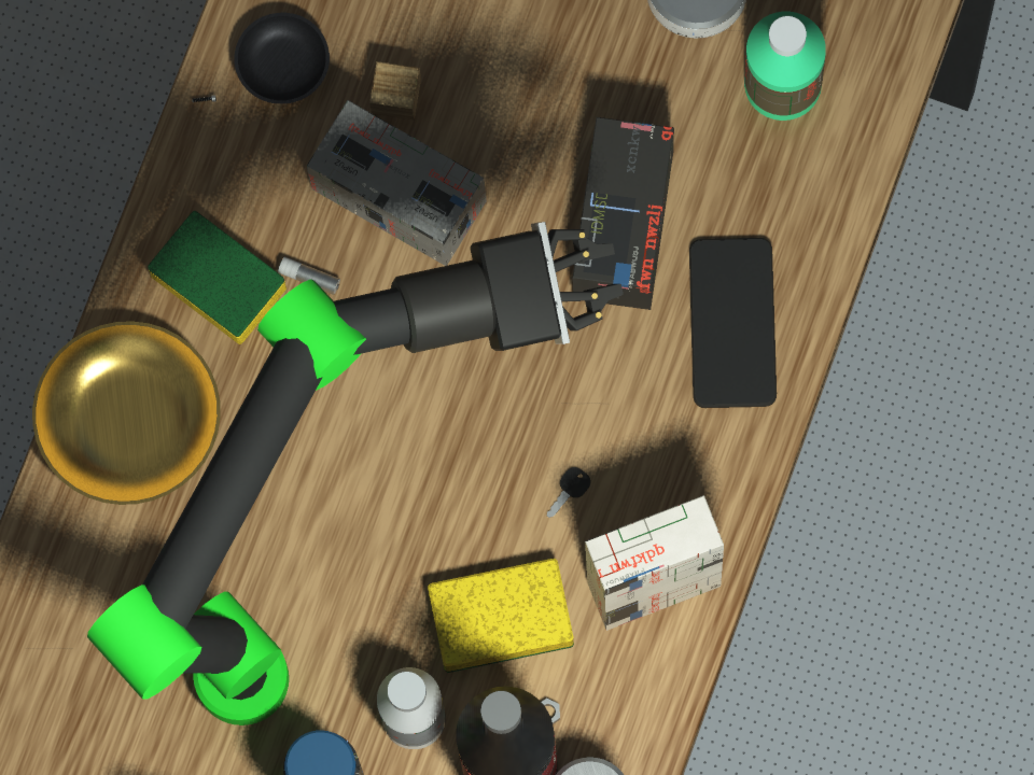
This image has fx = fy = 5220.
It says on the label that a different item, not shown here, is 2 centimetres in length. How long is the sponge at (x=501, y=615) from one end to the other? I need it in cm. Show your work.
Distance from the camera ≈ 421.4 cm
Edges: (436, 628), (565, 602)
Size in the image = √((565 - 436)² + (628 - 602)²) = 132 px
Physical size = distance from the camera · size in the image / focal length = 421.4 · 132 / 5220 = 10.7 cm
